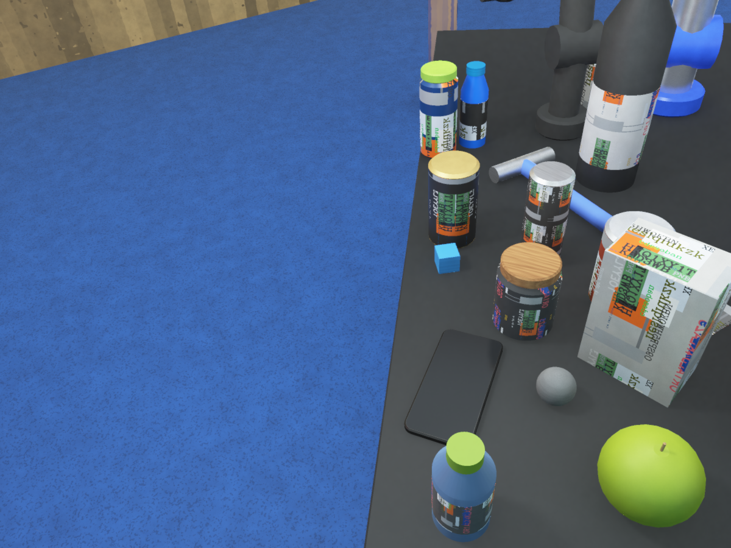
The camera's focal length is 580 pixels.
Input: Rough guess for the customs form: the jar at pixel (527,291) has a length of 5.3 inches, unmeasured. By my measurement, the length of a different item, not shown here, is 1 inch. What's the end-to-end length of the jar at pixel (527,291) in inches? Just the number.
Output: 4.4
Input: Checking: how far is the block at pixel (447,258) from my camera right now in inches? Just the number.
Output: 29.6
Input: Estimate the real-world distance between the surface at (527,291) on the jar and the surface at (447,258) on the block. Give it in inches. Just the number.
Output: 6.1
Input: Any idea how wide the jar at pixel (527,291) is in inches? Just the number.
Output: 2.7
